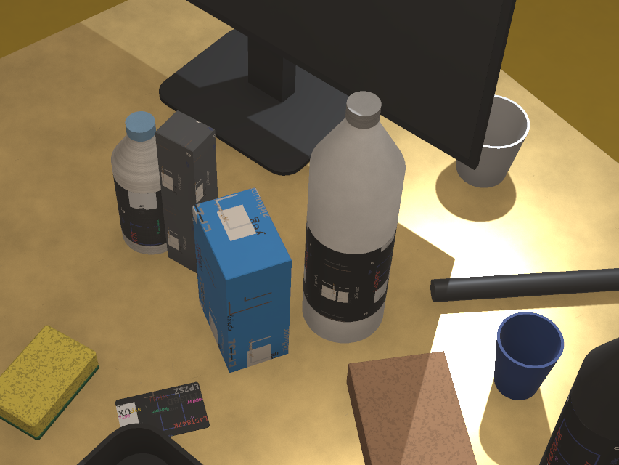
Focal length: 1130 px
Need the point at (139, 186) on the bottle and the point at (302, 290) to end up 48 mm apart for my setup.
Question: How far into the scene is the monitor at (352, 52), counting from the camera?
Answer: 1224 mm

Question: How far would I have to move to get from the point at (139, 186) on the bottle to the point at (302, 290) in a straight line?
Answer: 211 mm

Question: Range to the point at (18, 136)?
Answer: 1352 mm

